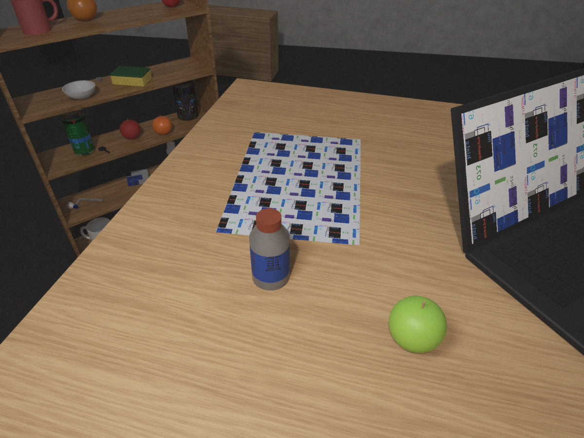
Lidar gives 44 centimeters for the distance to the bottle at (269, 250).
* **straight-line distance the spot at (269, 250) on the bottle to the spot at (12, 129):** 206.1 centimeters.
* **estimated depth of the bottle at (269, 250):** 44 centimeters.
